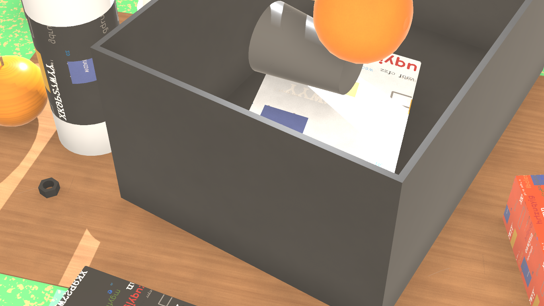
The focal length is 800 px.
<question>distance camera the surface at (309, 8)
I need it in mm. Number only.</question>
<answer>906</answer>
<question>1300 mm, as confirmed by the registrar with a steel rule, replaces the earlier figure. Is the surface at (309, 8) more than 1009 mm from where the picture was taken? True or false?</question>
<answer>true</answer>
